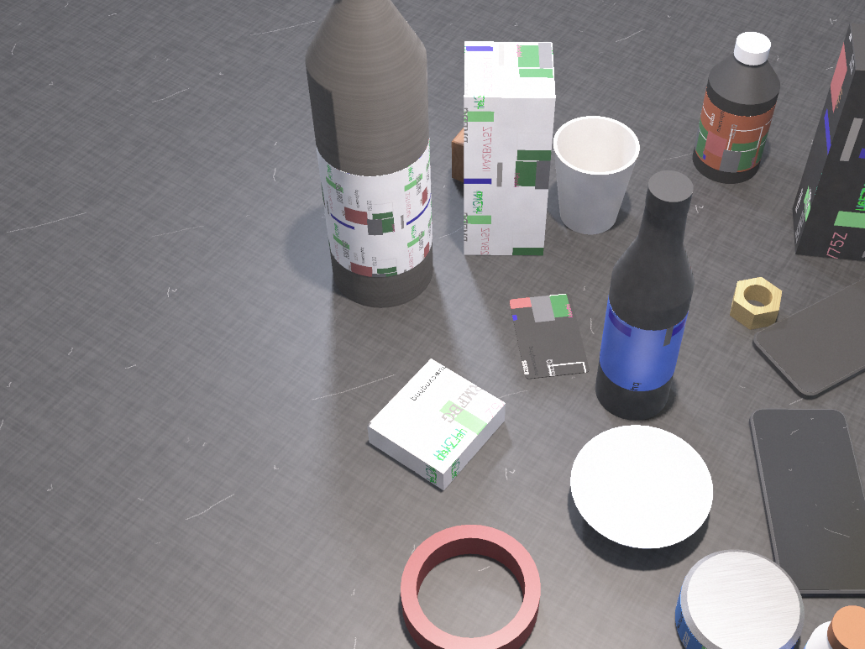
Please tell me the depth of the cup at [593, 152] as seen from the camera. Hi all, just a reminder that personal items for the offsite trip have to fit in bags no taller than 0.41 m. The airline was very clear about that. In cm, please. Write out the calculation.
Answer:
Real span: about 6.6 cm
Edges: (555, 162), (627, 186)
Span in the image = sqrt((627 - 555)^2 + (186 - 162)^2) = 76 px
Focal length: about 1170 px
Distance = focal length * real span / span in the image = 1170 * 6.6 / 76 = 101.6 cm
